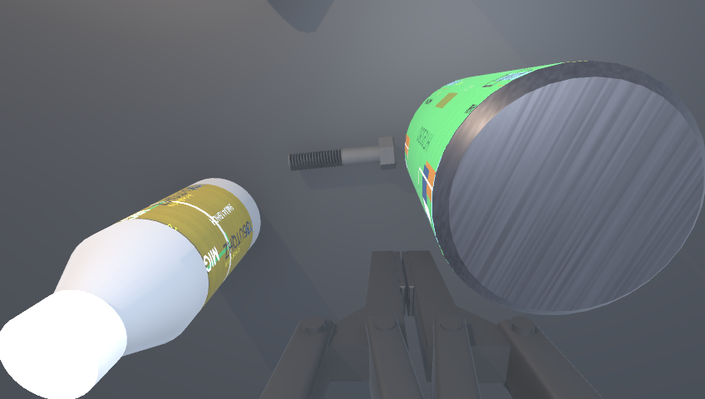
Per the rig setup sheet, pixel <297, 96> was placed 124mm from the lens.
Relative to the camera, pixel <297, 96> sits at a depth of 124mm.
